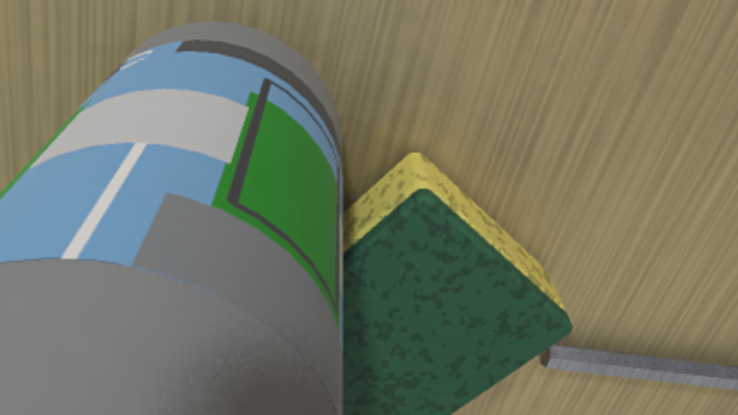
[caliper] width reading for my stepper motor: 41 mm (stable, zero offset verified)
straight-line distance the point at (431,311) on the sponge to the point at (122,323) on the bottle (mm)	105
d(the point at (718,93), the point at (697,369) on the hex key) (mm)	88
